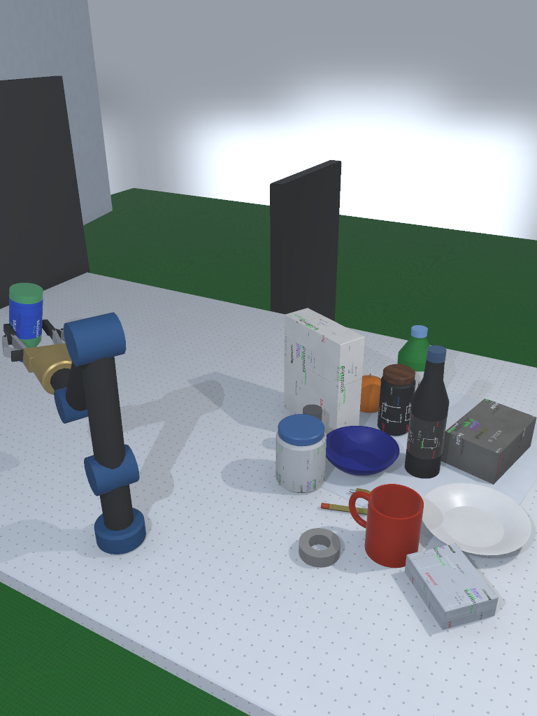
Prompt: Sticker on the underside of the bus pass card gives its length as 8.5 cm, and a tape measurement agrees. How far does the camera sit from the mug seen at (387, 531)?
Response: 89 cm.

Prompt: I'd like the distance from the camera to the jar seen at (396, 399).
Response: 116.9 cm.

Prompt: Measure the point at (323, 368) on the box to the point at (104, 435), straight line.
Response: 44.1 cm.

